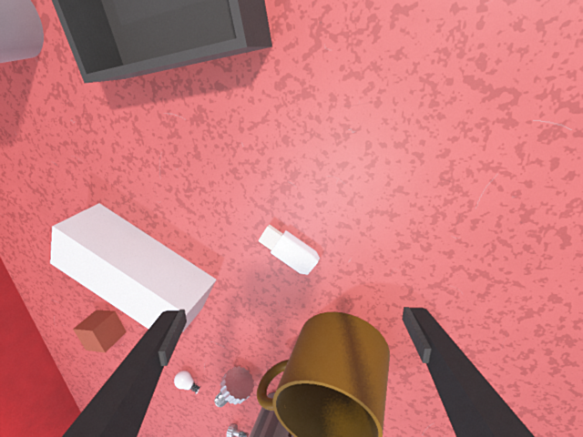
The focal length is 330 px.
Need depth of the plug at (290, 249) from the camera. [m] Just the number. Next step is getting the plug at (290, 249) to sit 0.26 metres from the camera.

0.29

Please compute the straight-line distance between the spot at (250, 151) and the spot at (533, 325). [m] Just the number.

0.264

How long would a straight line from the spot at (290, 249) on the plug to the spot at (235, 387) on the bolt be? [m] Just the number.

0.204

